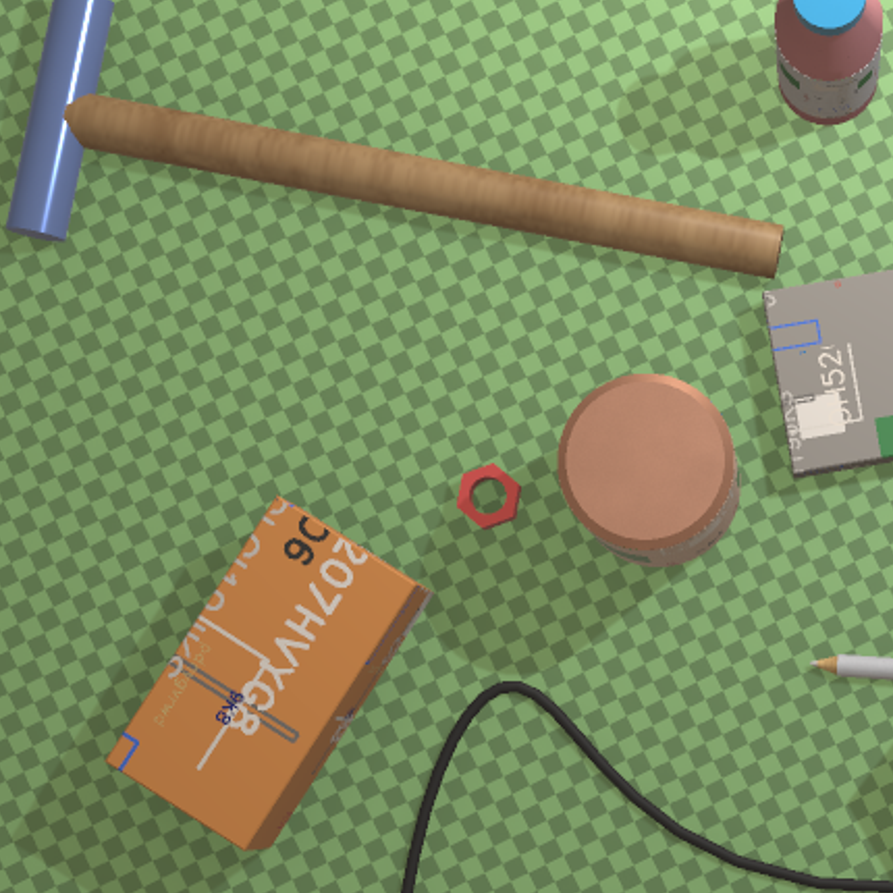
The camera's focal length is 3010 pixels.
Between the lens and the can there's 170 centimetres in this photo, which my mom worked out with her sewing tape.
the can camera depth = 170 centimetres
